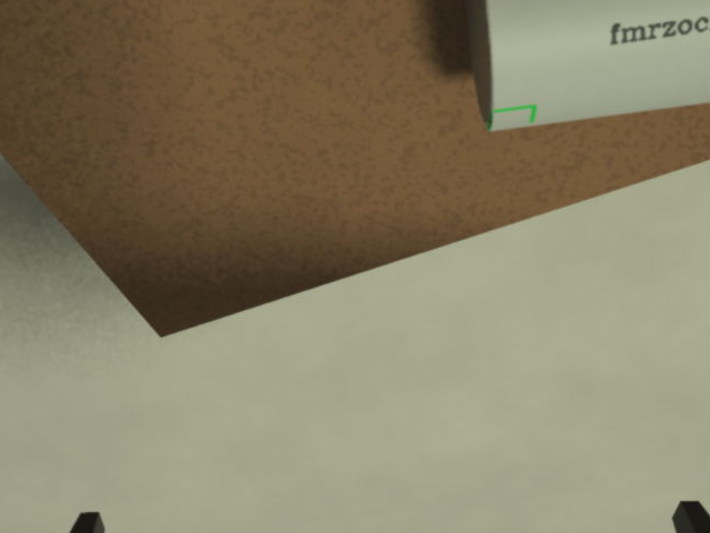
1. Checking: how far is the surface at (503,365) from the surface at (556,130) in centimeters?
16 cm
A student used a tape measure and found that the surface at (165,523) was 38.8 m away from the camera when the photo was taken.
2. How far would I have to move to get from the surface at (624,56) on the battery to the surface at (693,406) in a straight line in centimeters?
24.8 cm
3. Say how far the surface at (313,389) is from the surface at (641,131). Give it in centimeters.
18.5 cm
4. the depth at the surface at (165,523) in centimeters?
About 38.8 cm, going by the photo. Is 38.8 m a typo?
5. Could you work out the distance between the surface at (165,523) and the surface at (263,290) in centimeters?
23.3 cm
